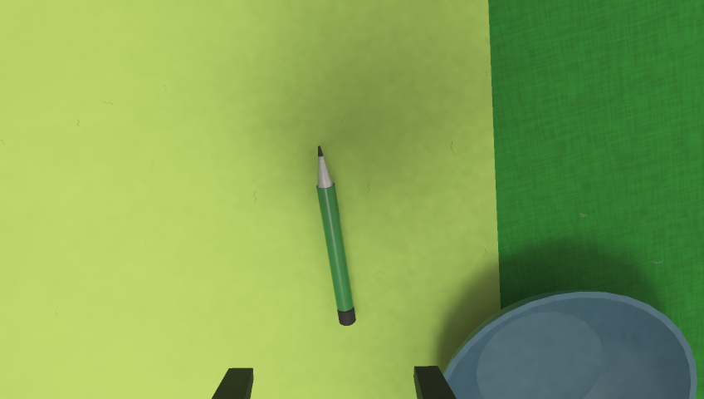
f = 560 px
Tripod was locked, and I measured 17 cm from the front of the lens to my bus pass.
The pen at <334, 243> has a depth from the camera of 25.8 cm.
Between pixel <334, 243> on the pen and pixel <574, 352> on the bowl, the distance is 14.2 cm.
